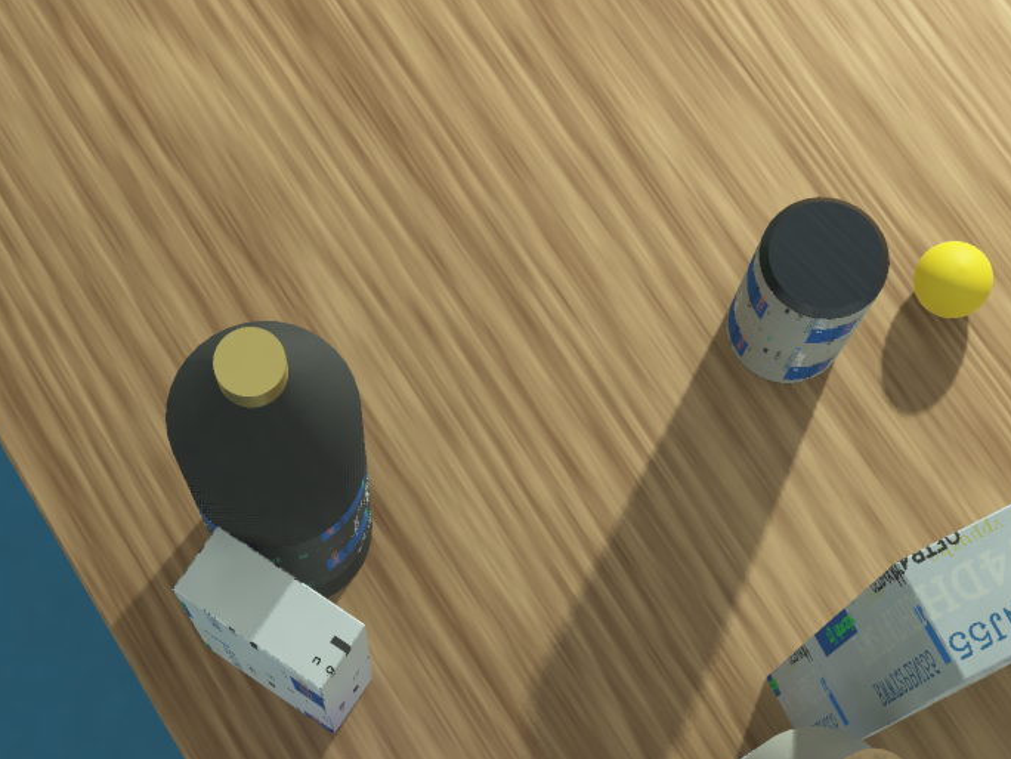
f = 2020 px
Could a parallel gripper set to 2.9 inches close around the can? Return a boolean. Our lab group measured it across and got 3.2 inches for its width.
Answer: False
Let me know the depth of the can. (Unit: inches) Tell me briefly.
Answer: The range from the camera to the can is 51.7 inches.
